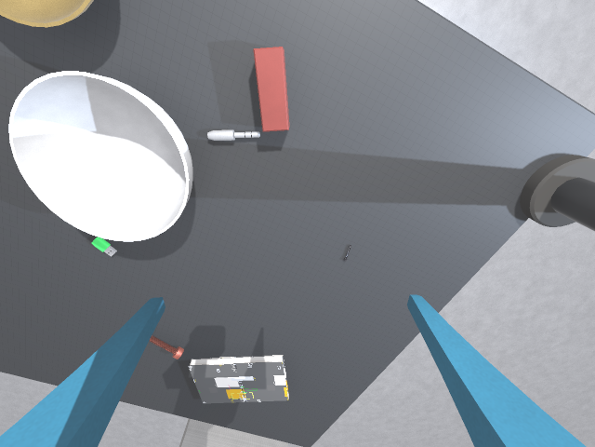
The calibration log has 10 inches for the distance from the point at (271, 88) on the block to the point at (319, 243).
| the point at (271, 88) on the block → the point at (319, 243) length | 10 inches |
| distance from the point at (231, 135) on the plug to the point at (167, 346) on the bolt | 18.5 inches |
